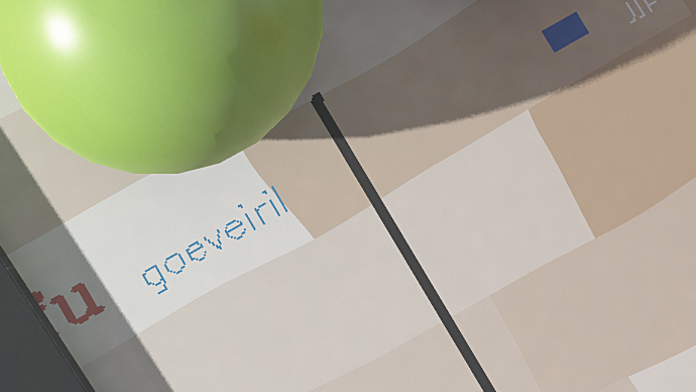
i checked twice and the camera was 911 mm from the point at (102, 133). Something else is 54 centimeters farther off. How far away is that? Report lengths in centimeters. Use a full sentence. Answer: That comes to 145.1 centimeters.
